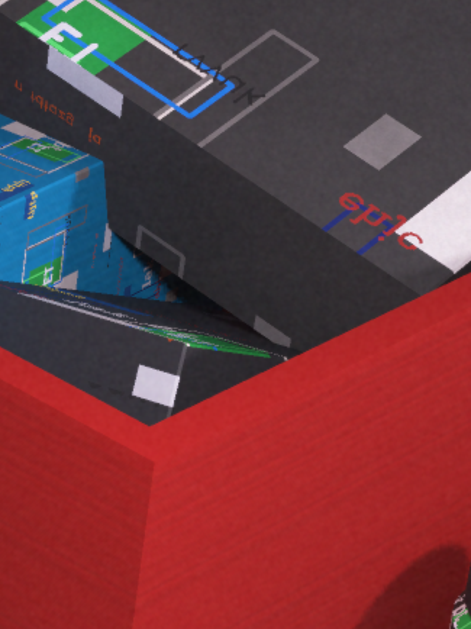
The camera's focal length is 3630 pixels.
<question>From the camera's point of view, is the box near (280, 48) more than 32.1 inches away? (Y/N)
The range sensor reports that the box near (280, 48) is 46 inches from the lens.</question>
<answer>Y</answer>
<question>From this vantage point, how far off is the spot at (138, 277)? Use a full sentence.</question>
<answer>Along the camera's viewing axis, the spot at (138, 277) is 47.9 inches out.</answer>
